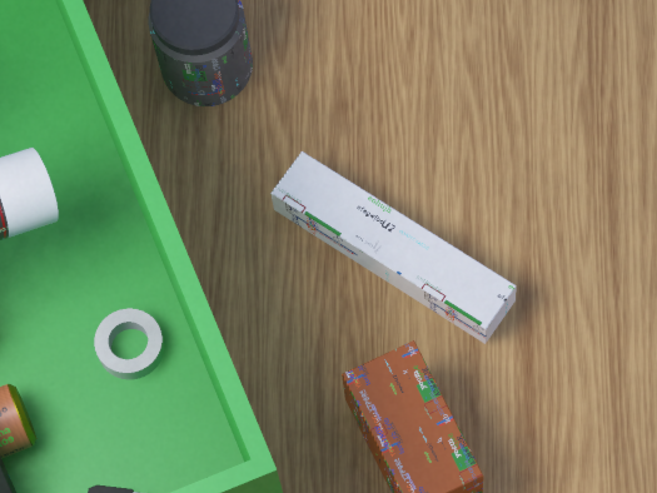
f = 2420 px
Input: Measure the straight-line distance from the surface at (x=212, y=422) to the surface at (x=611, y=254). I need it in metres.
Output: ~0.35 m
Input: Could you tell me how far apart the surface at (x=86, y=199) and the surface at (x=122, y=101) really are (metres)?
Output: ~0.22 m
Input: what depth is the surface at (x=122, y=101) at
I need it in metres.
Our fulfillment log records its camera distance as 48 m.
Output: About 1.81 m, going by the photo. Is 48 m a typo?
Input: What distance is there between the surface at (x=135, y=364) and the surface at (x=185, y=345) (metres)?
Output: ~0.05 m
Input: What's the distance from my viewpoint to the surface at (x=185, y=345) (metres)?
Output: ~1.97 m
